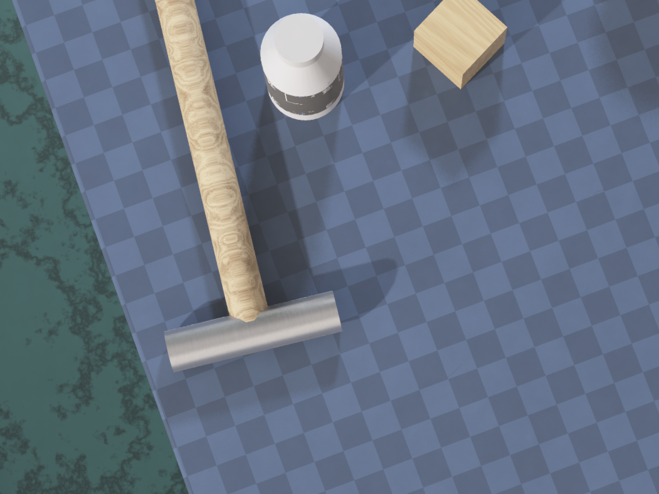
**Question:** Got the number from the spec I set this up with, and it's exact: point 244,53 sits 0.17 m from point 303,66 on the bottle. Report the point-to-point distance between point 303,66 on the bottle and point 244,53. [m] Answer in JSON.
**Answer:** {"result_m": 0.17}

